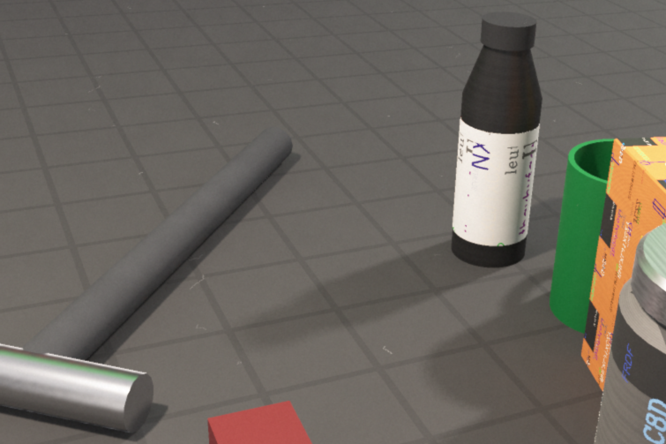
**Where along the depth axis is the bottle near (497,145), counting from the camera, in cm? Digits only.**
56.4

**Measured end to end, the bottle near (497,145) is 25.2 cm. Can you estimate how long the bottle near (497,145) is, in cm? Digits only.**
25.2

